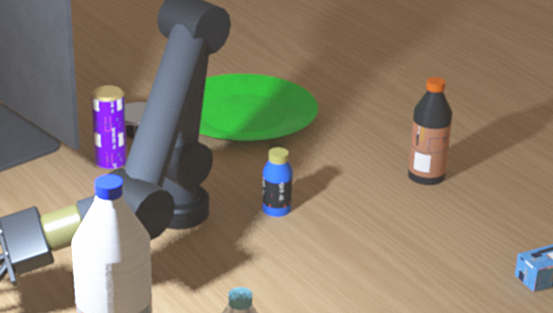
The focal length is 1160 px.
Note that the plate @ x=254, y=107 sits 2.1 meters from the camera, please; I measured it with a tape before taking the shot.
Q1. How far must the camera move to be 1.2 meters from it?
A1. 0.9 meters.

